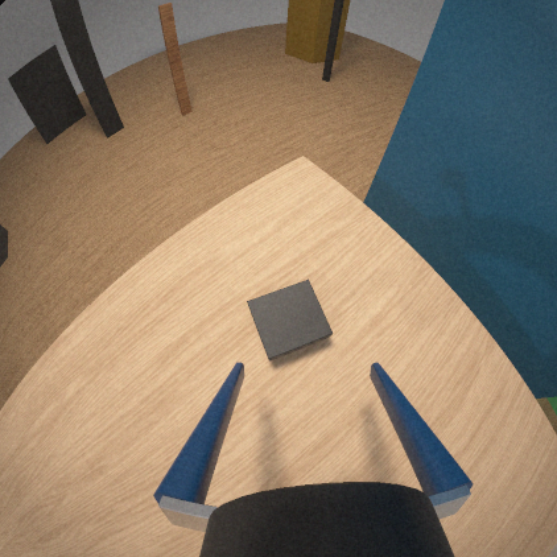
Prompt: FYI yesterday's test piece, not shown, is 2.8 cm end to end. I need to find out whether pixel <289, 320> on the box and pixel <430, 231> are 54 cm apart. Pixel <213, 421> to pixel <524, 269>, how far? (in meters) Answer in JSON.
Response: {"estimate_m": 0.683}

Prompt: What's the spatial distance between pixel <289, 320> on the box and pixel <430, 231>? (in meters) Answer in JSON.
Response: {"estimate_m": 0.581}

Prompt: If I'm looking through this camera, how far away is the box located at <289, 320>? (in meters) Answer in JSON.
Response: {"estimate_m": 0.244}

